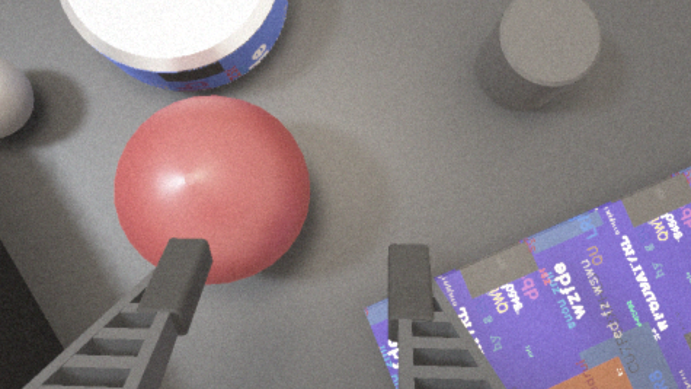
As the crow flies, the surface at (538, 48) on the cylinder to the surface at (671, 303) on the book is 11.8 cm.
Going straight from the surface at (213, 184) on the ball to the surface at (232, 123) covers 2.2 cm.
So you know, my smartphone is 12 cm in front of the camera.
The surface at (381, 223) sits 22.6 cm from the camera.
